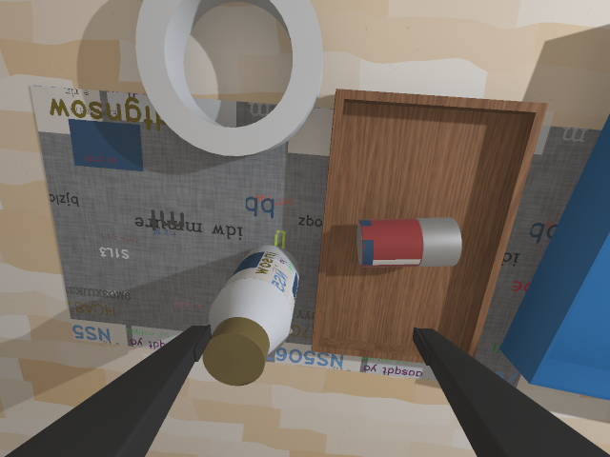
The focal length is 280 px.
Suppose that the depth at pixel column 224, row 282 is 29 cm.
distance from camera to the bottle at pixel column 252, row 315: 18 cm
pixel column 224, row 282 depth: 29 cm
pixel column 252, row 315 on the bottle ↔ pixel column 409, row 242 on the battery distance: 13 cm
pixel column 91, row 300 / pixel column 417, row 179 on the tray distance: 35 cm
